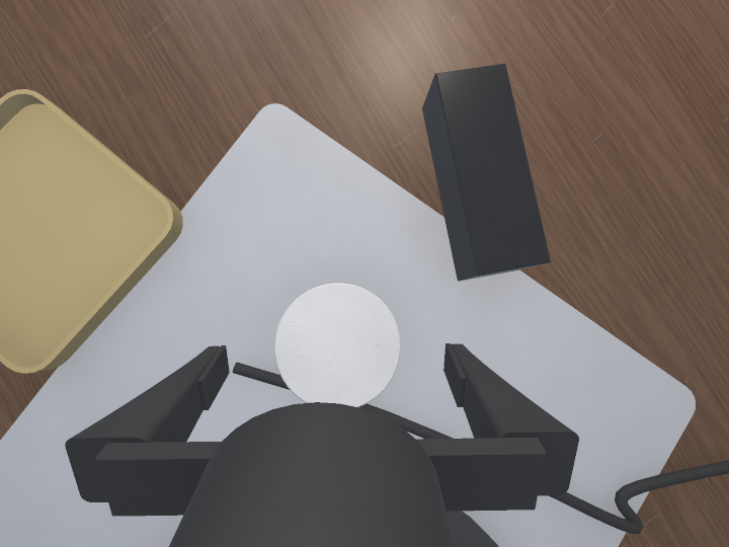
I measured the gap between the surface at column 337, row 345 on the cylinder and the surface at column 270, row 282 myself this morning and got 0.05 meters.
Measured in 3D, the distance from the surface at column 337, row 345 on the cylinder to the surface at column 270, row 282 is 0.05 meters.
